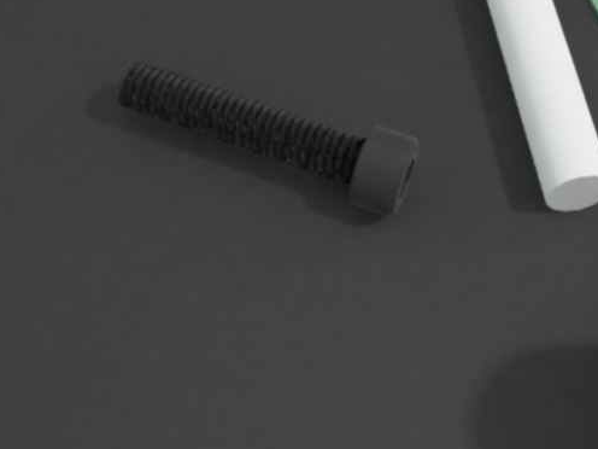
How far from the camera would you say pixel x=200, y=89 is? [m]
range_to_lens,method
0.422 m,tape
0.422

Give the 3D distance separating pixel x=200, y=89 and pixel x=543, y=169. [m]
0.138

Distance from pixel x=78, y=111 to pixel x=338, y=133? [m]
0.113

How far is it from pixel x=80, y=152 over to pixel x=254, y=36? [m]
0.094

